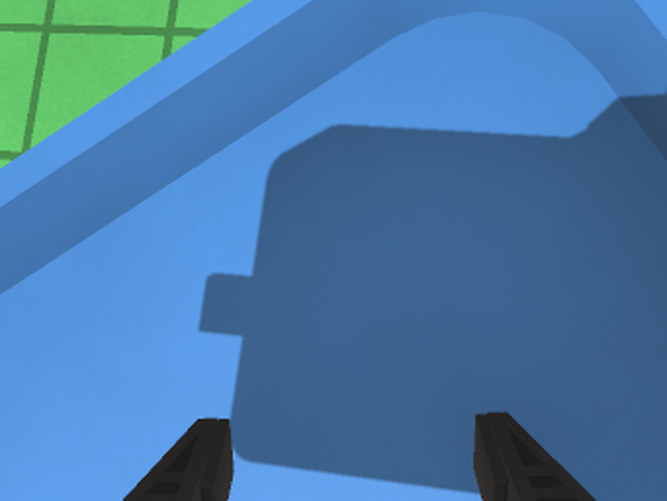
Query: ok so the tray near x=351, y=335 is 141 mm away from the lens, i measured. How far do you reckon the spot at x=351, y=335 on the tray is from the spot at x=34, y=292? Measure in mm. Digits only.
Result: 69
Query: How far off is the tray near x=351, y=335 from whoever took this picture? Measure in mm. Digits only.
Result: 141
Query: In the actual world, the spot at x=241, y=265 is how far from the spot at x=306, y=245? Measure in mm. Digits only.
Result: 14
